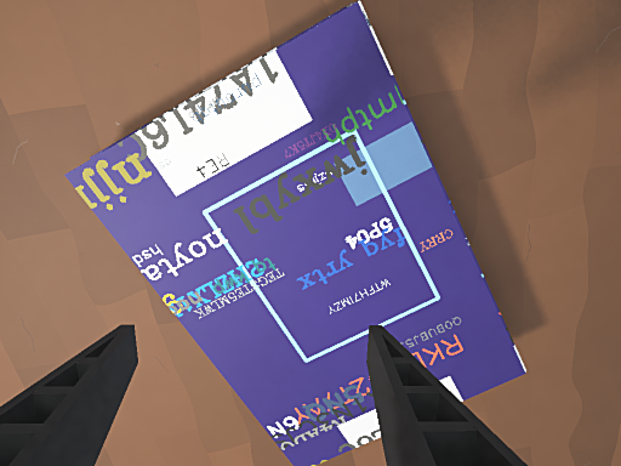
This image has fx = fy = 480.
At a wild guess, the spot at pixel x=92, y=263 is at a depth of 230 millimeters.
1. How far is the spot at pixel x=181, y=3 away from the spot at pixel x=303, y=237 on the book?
104 millimeters.
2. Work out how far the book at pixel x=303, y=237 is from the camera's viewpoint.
202 millimeters.
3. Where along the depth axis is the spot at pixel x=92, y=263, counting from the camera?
232 millimeters.
